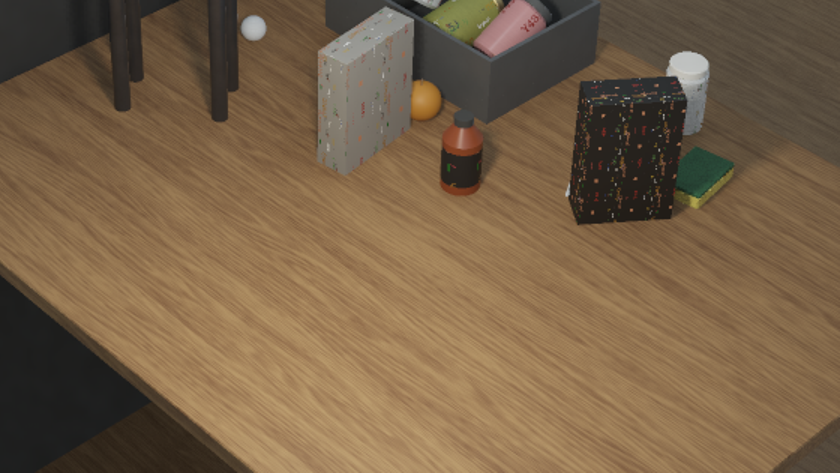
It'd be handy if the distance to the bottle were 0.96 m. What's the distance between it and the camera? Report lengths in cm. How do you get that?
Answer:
Actual size ≈ 6.1 cm
Opposite edges: (441, 152), (481, 154)
Size in the image = √((481 − 441)² + (154 − 152)²) = 40 px
Focal length ≈ 1980 px
Distance = focal length × actual size ÷ size in the image = 1980 × 6.1 ÷ 40 = 301.9 cm
